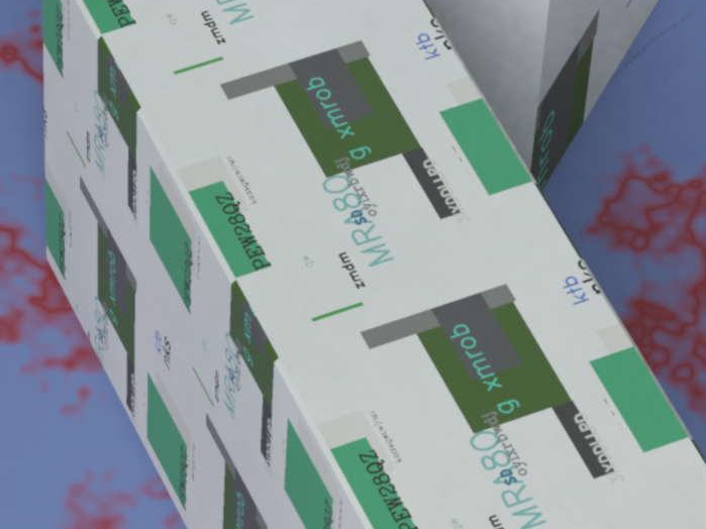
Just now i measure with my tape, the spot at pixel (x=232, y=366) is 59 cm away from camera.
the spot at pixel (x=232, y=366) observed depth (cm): 59
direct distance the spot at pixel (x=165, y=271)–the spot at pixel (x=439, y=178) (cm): 4.1
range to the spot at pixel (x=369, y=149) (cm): 59.3
